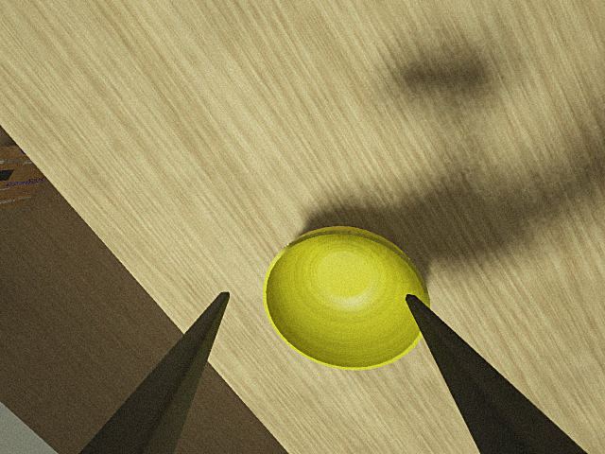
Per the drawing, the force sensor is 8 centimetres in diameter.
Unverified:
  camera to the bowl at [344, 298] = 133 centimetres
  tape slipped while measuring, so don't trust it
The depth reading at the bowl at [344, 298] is 24 centimetres.
